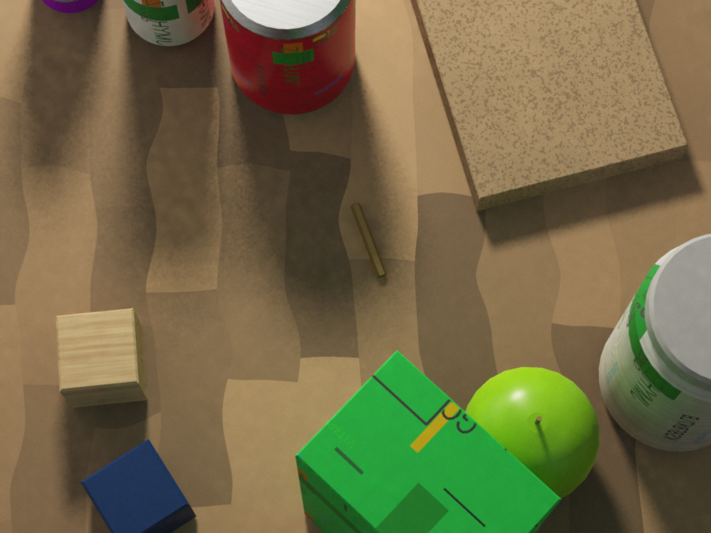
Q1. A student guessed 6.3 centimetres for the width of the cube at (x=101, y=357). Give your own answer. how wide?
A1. ~4.6 centimetres

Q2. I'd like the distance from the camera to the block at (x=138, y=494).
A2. ~84.5 centimetres

